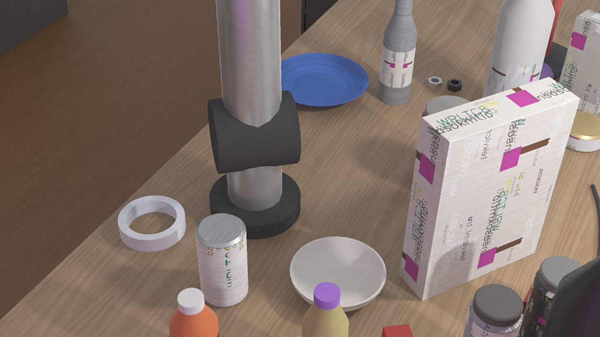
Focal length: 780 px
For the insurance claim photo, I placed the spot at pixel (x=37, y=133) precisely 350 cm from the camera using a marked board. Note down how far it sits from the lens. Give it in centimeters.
350 cm
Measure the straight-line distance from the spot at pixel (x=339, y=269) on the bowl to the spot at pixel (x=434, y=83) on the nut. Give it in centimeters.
approximately 73.6 cm
